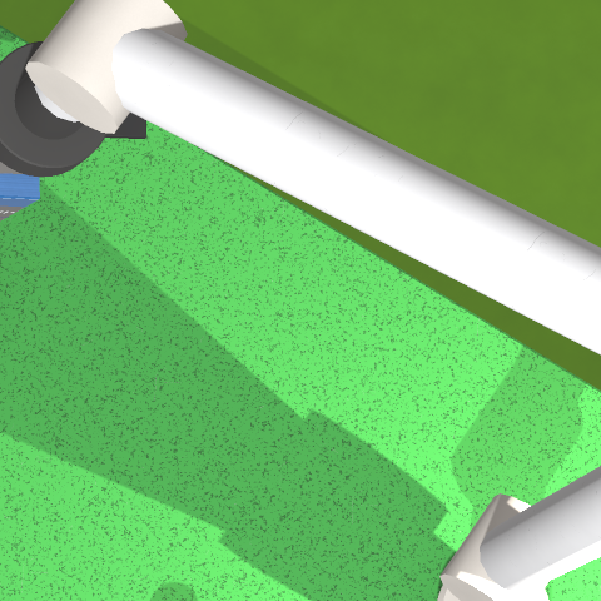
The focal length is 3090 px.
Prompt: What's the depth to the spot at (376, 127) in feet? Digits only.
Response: 10.5

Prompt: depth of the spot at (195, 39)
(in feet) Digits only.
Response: 10.6

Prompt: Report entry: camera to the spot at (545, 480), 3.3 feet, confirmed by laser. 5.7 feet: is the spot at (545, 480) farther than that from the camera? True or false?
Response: False

